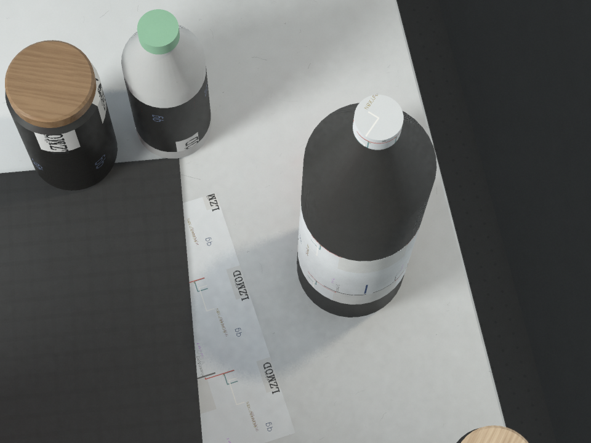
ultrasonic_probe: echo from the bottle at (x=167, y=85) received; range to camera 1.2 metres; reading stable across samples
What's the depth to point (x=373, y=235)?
roughly 1.071 metres

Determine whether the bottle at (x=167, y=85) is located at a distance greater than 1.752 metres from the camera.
no

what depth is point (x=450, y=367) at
roughly 1.287 metres

